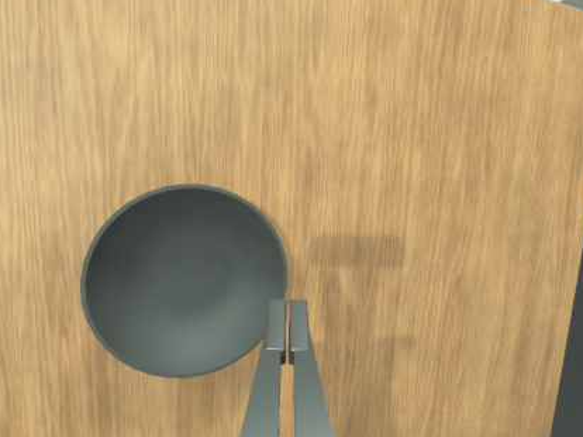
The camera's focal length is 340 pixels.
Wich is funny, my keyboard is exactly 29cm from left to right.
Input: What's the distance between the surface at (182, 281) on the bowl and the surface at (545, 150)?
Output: approximately 43.3cm
